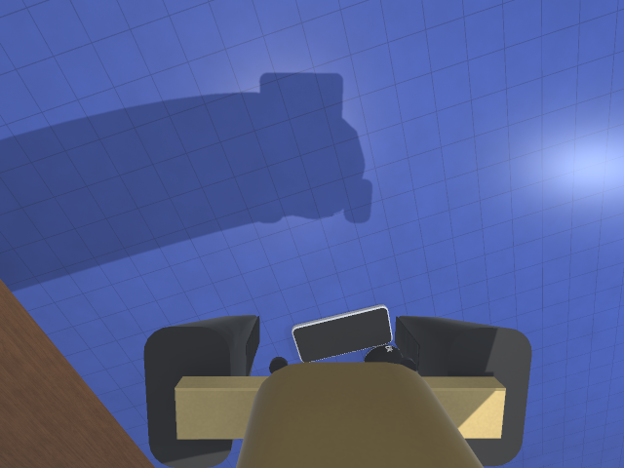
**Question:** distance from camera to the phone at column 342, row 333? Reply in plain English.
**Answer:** The phone at column 342, row 333 has a depth from the camera of 43.9 cm.

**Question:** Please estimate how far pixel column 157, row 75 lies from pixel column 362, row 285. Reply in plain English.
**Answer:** A straight line from pixel column 157, row 75 to pixel column 362, row 285 would be 37 cm long.

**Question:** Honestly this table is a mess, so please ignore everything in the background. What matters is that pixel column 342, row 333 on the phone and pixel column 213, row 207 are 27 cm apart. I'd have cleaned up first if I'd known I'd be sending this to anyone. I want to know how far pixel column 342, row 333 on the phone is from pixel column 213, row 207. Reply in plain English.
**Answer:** The direct distance between pixel column 342, row 333 on the phone and pixel column 213, row 207 works out to 27 cm.

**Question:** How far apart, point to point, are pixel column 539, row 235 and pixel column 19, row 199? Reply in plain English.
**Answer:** The 3D distance between pixel column 539, row 235 and pixel column 19, row 199 comes to 69.5 cm.

